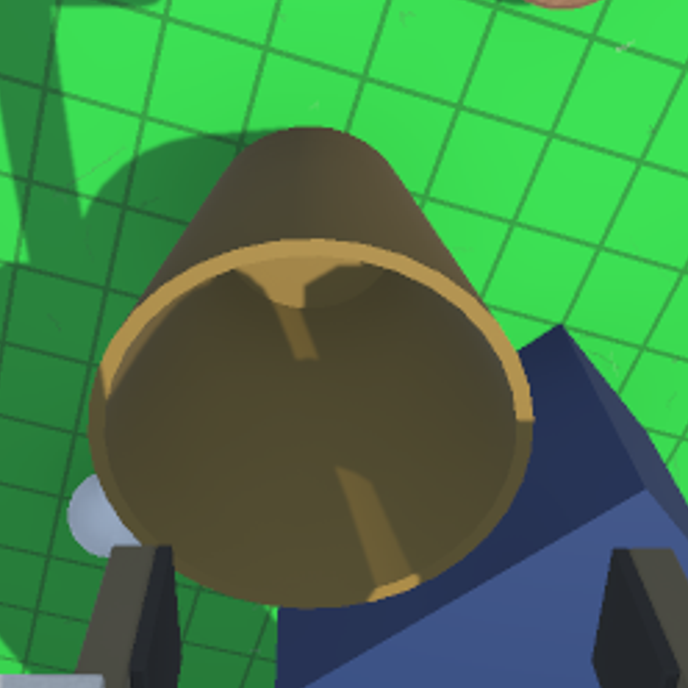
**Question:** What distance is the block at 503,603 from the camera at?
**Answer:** 228 mm

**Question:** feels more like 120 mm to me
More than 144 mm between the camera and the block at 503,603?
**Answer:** Yes

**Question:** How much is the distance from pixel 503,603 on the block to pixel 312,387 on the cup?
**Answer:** 71 mm

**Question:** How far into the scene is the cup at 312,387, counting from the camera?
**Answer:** 243 mm

